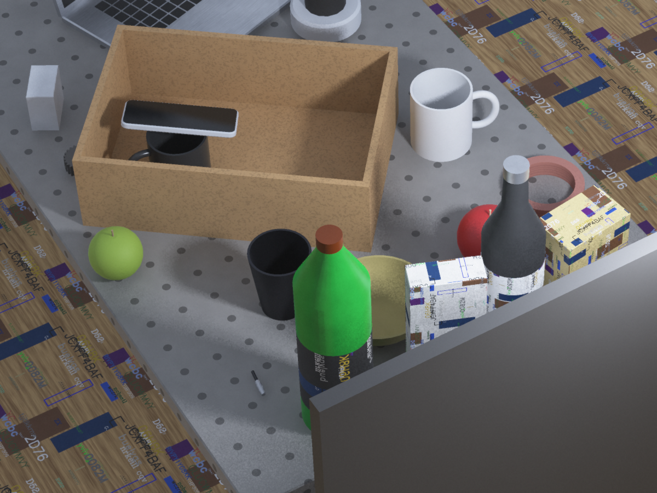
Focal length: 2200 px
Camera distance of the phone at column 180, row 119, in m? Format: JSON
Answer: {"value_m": 2.85}
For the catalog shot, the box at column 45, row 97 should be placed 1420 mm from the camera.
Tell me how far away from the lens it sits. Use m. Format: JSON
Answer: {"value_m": 2.95}
